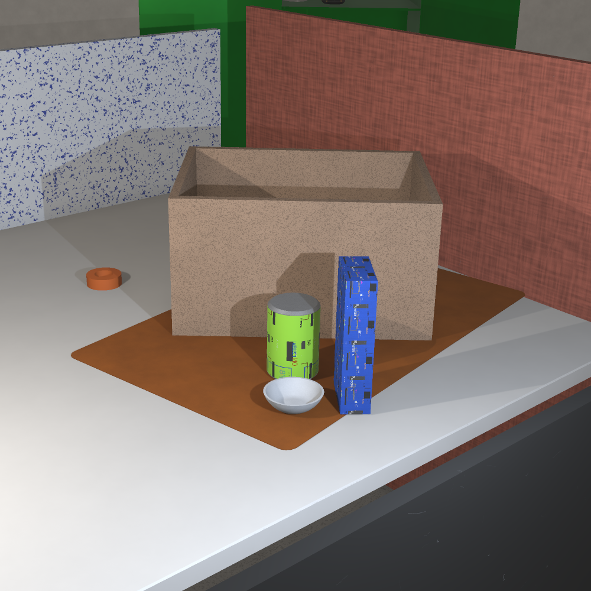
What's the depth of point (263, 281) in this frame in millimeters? The depth is 1492 millimeters.
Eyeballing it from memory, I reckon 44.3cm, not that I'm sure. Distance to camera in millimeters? Approximately 1492 millimeters.
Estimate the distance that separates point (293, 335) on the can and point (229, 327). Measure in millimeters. 191 millimeters or so.
